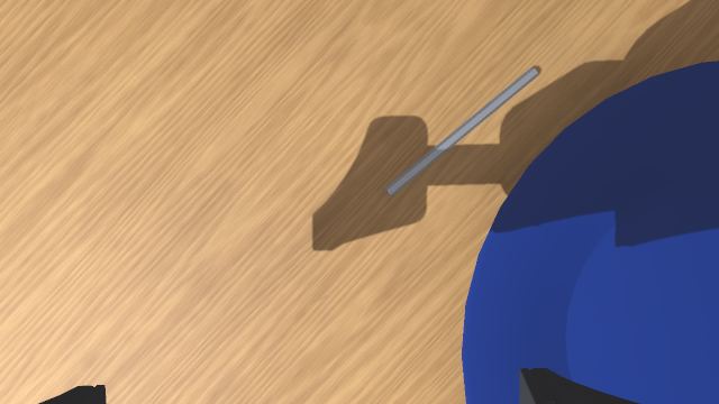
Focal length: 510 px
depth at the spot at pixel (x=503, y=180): 0.22 m
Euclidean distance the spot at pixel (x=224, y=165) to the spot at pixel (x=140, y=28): 0.07 m
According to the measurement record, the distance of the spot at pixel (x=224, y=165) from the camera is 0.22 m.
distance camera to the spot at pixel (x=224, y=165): 0.22 m
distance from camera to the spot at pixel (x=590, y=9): 0.22 m
